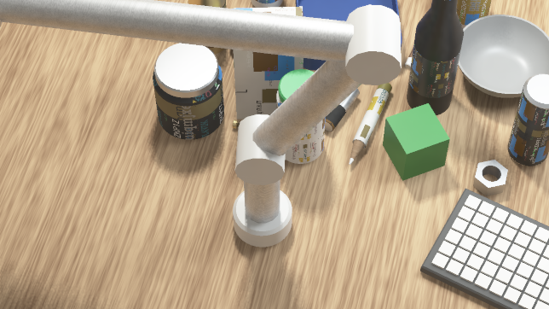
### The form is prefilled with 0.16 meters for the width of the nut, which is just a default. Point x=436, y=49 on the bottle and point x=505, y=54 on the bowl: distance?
about 0.2 meters

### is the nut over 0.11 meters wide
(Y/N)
N

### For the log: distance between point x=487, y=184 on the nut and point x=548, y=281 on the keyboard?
about 0.15 meters

